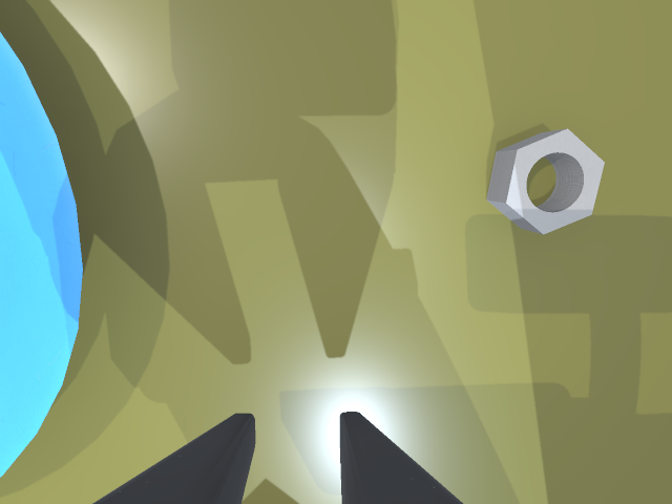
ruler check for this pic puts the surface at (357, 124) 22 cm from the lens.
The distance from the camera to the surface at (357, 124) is 22 cm.
